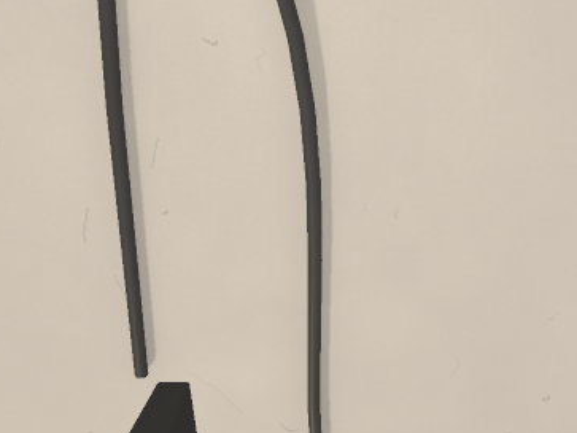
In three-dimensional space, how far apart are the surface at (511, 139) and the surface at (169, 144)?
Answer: Roughly 75 mm
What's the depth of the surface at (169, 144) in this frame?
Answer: Roughly 143 mm
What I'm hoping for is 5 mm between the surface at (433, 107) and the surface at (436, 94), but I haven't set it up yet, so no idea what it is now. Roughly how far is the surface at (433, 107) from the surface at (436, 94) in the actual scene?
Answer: Roughly 3 mm
